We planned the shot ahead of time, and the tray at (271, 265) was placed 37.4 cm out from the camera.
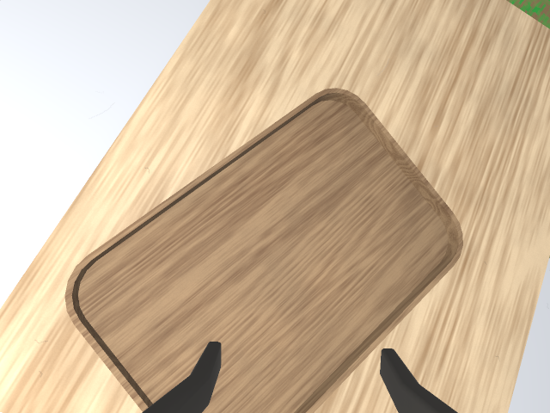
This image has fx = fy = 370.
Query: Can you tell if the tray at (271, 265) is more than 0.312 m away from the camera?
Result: Yes
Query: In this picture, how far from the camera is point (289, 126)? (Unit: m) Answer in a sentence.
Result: That's 0.407 m.
